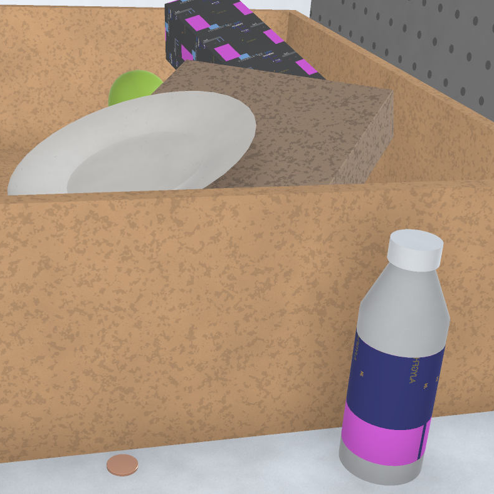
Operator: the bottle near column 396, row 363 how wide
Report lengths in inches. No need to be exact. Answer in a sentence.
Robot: I'd estimate 2 in.
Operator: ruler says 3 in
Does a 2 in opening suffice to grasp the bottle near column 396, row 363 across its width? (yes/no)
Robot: no
